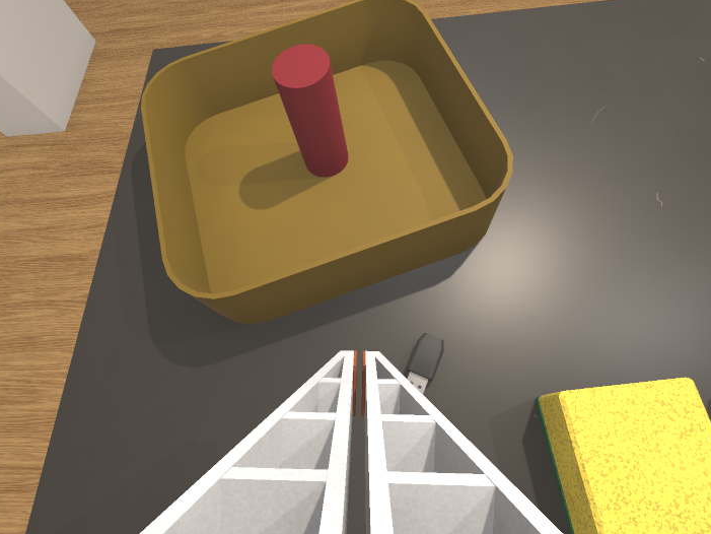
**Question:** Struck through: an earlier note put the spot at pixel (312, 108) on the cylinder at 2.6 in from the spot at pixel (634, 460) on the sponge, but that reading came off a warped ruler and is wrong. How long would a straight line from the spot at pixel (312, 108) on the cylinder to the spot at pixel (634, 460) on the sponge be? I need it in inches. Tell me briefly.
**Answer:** That's roughly 9.9 in.

